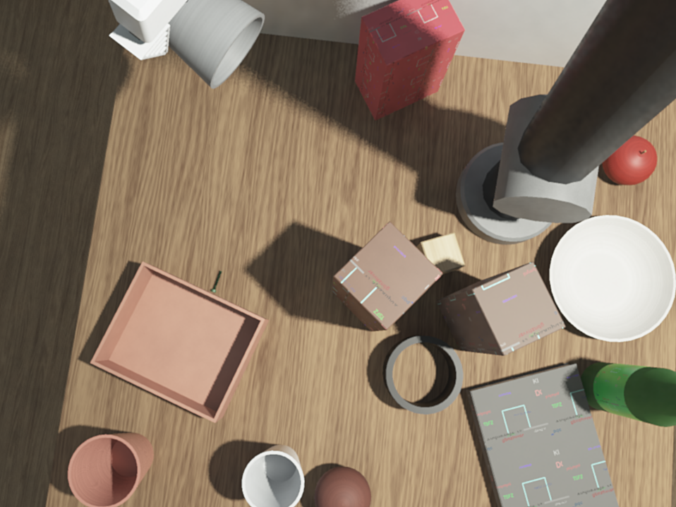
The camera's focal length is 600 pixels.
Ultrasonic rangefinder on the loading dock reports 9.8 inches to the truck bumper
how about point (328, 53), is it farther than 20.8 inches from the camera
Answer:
yes
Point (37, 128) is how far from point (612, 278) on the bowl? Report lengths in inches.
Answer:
57.9 inches
